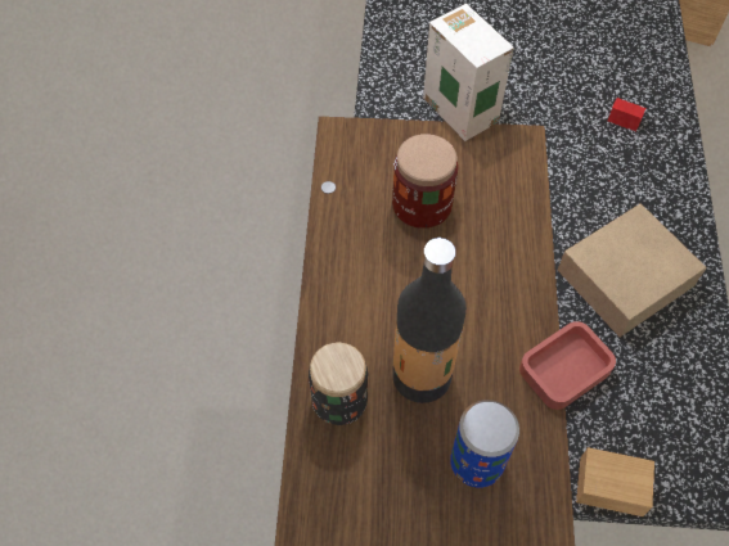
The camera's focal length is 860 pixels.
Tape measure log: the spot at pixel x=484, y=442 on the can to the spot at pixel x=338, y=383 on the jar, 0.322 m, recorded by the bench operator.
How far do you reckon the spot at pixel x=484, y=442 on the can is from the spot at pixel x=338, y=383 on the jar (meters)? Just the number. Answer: 0.322
